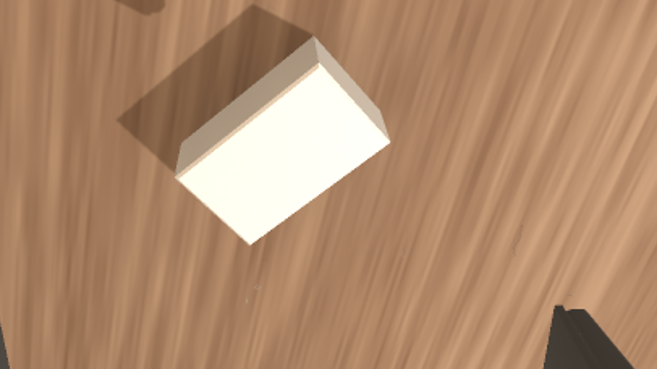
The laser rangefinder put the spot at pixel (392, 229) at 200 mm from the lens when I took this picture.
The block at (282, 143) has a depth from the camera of 163 mm.
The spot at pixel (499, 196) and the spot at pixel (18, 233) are 129 mm apart.
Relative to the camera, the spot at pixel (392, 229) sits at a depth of 200 mm.
